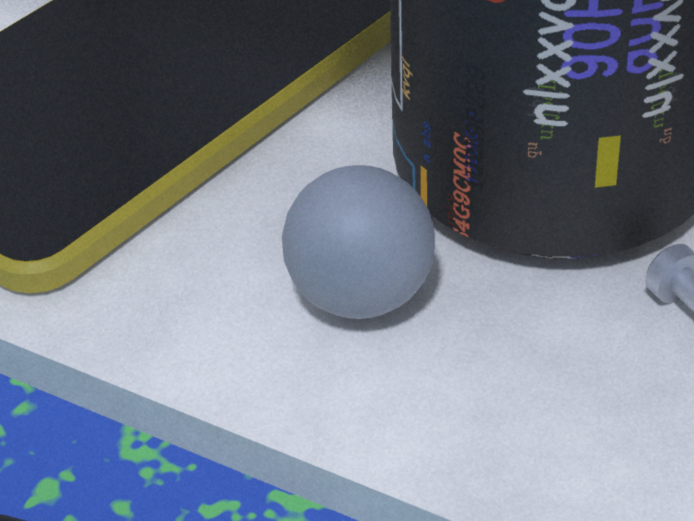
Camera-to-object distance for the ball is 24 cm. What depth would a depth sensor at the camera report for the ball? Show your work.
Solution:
Distance from the camera = 24.0 cm (your figure)
There's nothing to calculate: the depth is 24.0 cm.
